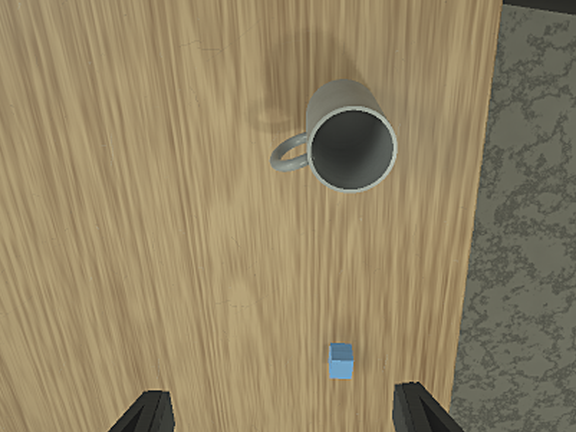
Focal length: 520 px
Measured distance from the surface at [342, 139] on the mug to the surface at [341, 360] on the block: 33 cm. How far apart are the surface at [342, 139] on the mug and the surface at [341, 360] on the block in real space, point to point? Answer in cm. 33cm
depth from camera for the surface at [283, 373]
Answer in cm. roughly 82.6cm
